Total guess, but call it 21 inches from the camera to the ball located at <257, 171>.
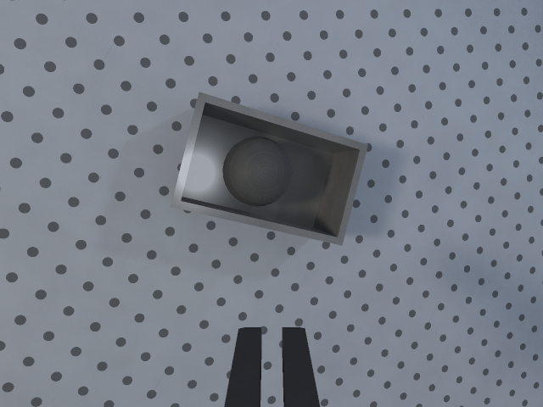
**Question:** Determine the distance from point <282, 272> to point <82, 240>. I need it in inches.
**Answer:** 5.2 inches

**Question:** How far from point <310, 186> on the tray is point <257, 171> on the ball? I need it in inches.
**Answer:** 2.5 inches

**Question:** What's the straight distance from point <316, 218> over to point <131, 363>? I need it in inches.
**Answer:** 6.2 inches

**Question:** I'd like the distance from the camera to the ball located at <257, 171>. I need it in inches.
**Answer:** 8.1 inches

